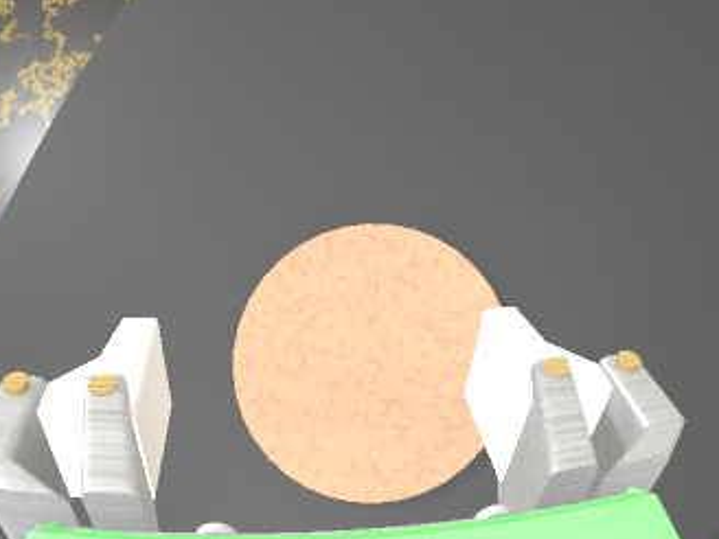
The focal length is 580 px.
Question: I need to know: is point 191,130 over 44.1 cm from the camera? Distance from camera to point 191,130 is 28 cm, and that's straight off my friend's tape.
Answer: nope

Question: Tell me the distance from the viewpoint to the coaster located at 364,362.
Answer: roughly 26.2 cm

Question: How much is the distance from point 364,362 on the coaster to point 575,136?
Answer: roughly 15.8 cm

